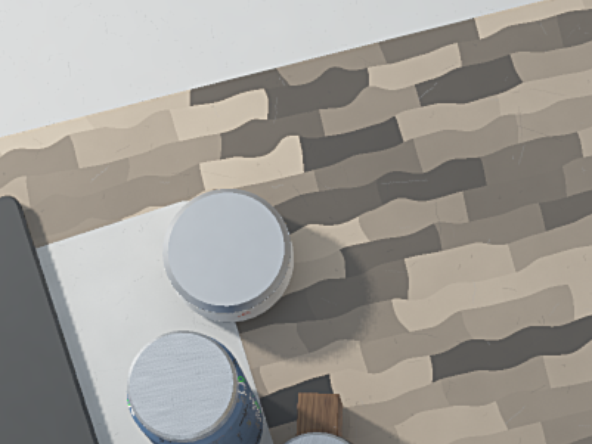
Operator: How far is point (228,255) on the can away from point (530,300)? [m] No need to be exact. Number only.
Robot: 0.2
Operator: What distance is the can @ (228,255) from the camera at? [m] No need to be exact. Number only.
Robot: 1.4
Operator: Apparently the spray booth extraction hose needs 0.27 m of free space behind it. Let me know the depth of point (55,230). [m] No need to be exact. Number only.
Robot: 1.4
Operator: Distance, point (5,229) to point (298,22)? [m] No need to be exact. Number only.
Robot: 1
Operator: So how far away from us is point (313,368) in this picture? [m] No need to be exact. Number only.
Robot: 1.4
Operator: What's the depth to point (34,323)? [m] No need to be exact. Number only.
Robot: 1.4
